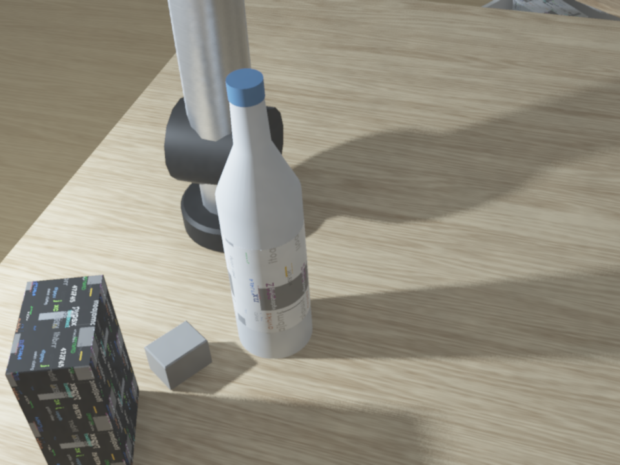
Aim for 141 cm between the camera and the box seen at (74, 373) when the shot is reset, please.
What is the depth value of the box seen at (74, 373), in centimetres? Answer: about 64.6 cm
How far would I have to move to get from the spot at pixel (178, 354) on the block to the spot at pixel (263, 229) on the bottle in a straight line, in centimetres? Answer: about 16.7 cm
